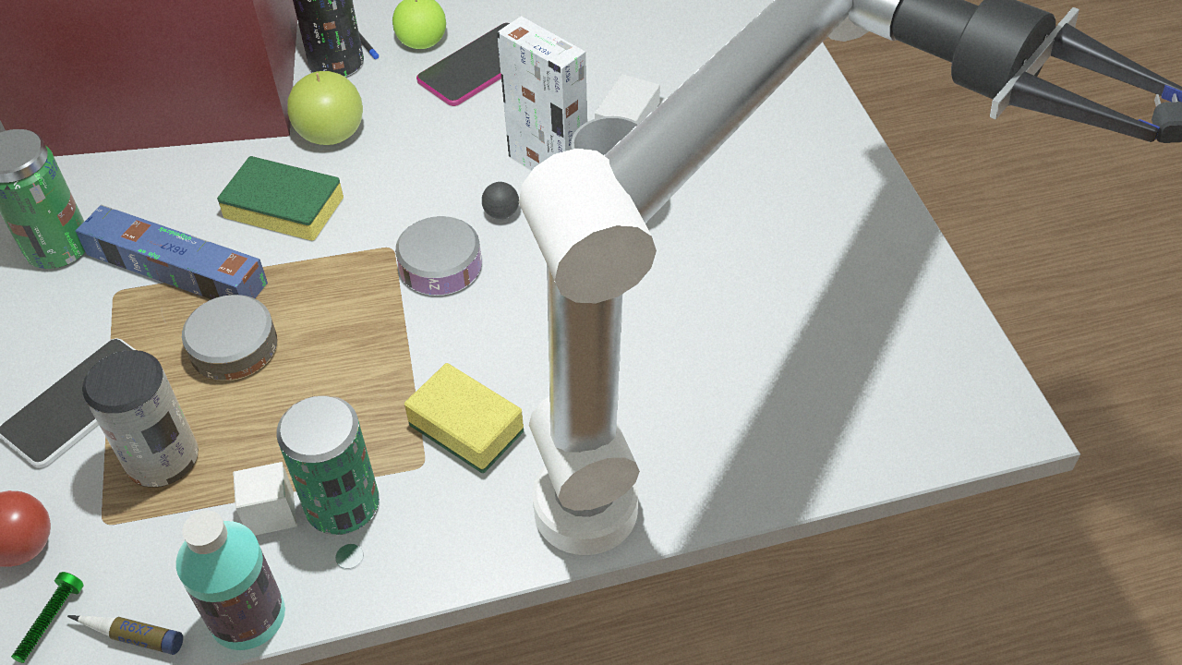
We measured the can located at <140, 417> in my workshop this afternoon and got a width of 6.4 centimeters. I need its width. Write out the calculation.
True span: about 6.4 cm (as stated)
So the width is 6.4 cm.
